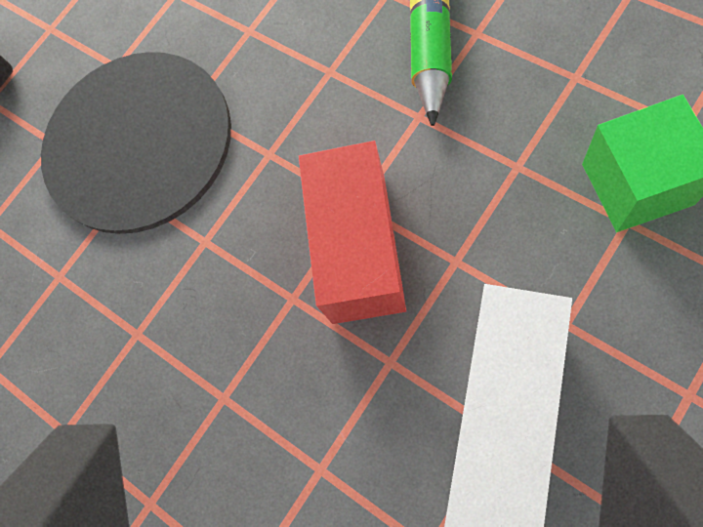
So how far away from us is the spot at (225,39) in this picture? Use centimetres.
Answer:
28.7 centimeters
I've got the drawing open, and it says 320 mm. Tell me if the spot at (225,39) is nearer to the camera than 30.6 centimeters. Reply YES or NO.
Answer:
NO
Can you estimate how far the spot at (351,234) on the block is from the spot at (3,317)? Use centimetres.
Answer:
17 centimeters
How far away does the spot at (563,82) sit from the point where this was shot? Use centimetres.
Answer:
28.3 centimeters
